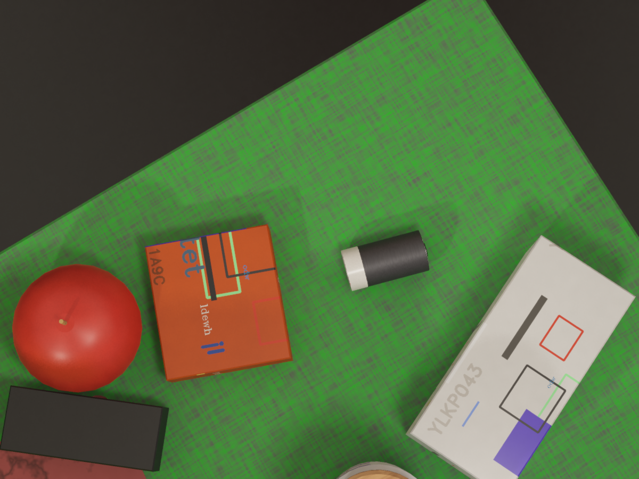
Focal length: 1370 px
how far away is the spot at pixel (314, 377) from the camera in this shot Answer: about 0.853 m
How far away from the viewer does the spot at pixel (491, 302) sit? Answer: about 0.856 m
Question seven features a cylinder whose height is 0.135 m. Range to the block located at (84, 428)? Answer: about 0.824 m
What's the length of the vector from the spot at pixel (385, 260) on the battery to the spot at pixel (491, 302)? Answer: about 0.075 m
